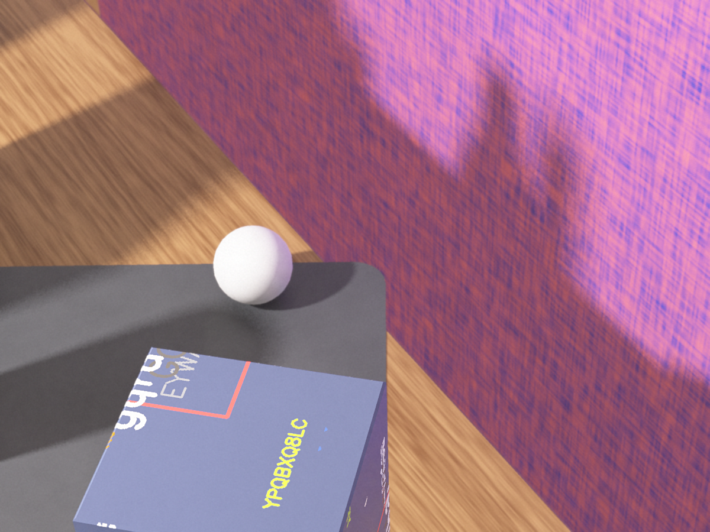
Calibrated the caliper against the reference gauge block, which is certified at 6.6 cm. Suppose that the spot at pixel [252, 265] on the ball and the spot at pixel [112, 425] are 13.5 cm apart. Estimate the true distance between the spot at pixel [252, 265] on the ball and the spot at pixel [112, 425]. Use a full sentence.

Measured in 3D, the distance from the spot at pixel [252, 265] on the ball to the spot at pixel [112, 425] is 13.5 cm.

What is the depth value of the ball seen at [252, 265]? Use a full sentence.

Along the camera's viewing axis, the ball seen at [252, 265] is 98.6 cm out.

